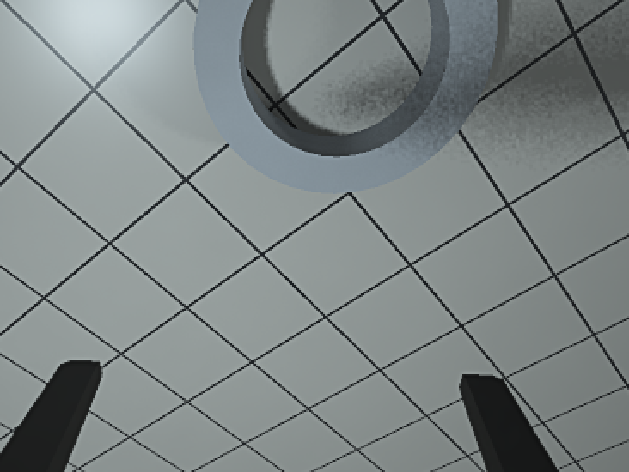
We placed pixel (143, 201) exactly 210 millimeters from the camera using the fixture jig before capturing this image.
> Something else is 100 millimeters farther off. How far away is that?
310 millimeters
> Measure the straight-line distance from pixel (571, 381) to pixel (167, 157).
246 millimeters
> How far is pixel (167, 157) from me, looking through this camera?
201 millimeters
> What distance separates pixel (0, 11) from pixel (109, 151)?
60 millimeters
